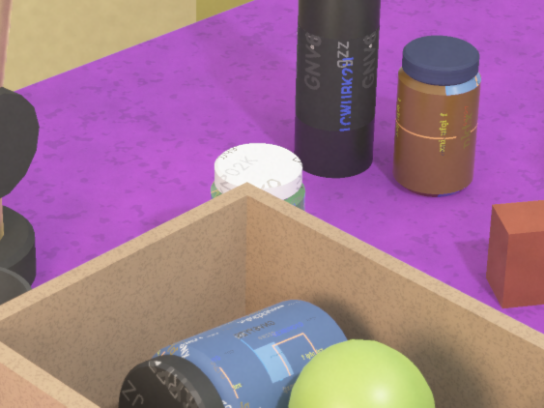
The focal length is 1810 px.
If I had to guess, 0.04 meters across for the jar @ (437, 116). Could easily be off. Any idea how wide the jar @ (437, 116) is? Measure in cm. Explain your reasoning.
Distance from the camera ≈ 130.9 cm
Edge pixels: (396, 113), (477, 119)
Span in the image = √((477 - 396)² + (119 - 113)²) = 81 px
Physical span = distance from the camera × span in the image / focal length = 130.9 × 81 / 1810 = 5.9 cm
